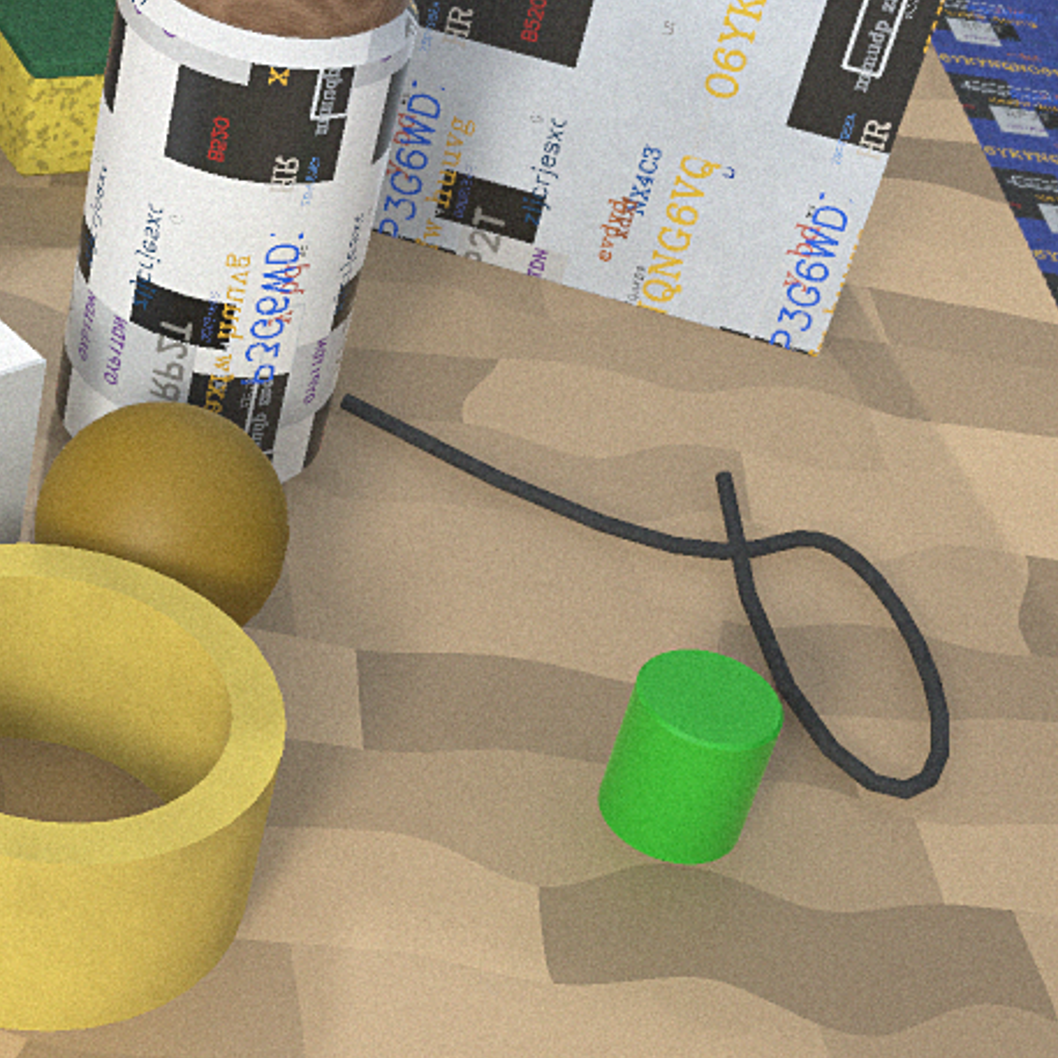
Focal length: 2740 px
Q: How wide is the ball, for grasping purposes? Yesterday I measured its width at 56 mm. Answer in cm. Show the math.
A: True size: about 5.6 cm (from the question)
There's nothing to calculate: the width is 5.6 cm.
